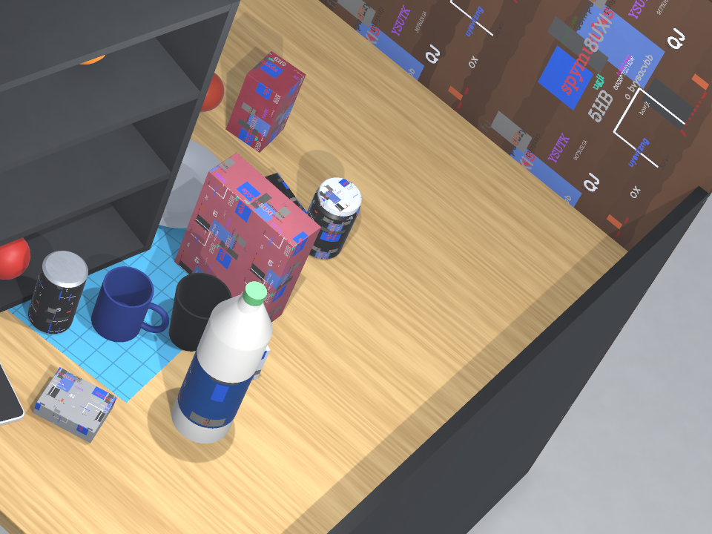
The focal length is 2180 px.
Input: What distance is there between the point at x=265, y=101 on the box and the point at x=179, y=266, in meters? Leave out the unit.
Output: 0.31
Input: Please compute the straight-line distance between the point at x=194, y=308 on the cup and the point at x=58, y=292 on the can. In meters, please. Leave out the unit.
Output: 0.24
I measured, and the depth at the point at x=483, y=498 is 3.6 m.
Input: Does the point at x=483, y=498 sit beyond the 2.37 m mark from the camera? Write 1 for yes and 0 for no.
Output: 1
